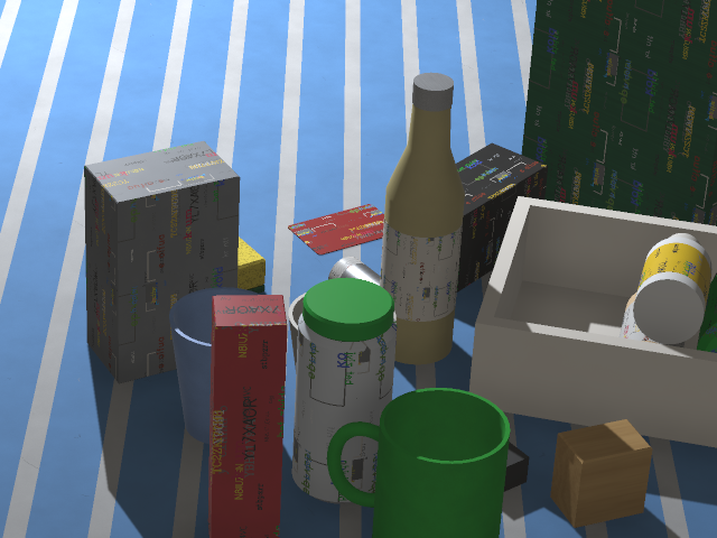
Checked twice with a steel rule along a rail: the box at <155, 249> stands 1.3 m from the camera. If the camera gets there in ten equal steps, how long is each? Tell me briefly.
It works out to 0.13 m.

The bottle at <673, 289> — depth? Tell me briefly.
That's 1.29 m.

